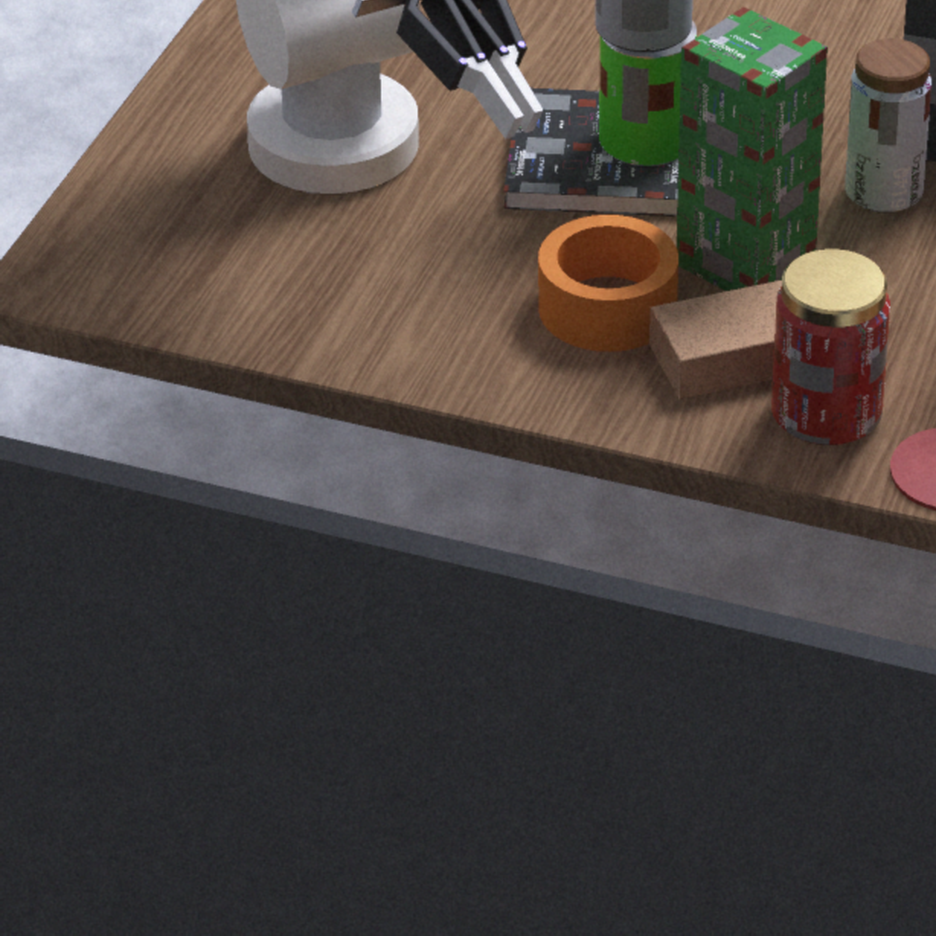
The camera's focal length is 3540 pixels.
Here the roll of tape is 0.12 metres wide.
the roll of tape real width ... 0.12 metres
